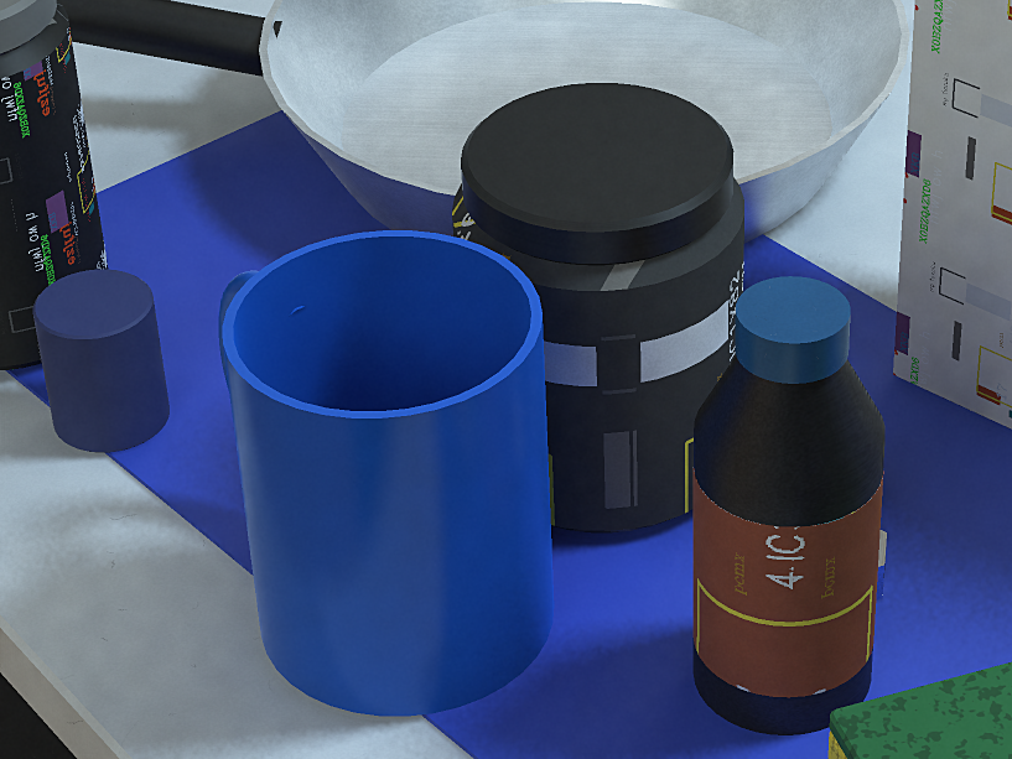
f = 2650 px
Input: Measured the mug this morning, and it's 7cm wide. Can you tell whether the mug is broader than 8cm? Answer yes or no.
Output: no
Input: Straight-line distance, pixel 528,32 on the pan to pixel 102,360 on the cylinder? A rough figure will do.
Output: 24cm
